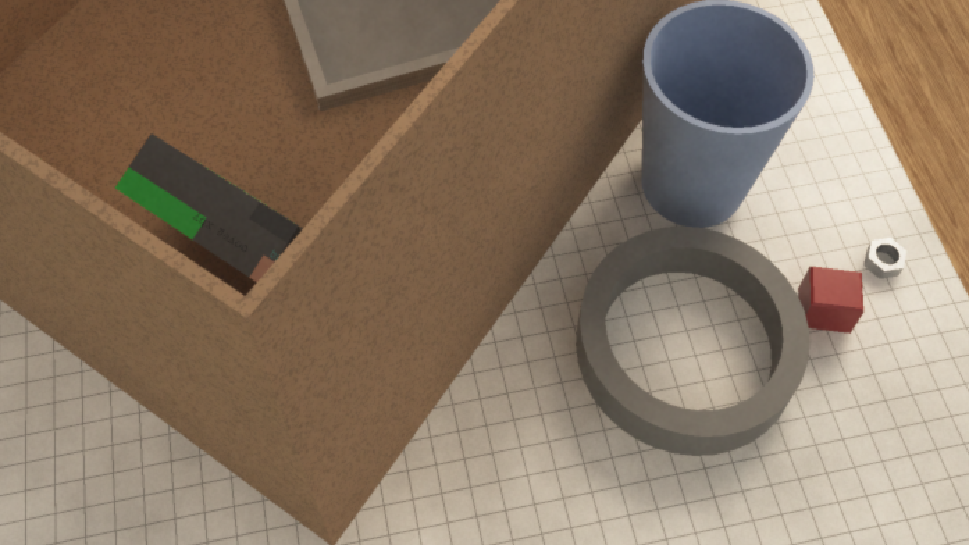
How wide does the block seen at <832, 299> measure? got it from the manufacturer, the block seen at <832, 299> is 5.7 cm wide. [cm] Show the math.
Real size = 5.7 cm (from the question)
Answer: 5.7 cm
